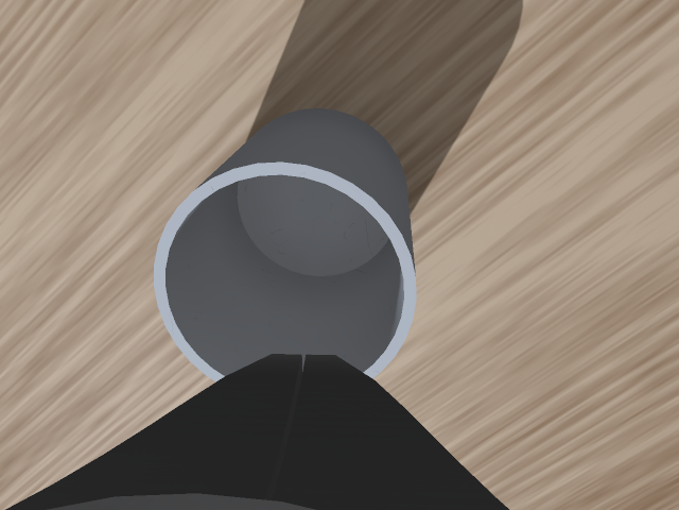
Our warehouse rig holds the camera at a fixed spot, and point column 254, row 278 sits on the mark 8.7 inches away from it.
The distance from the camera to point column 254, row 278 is 8.7 inches.
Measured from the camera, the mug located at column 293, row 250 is 9.5 inches away.
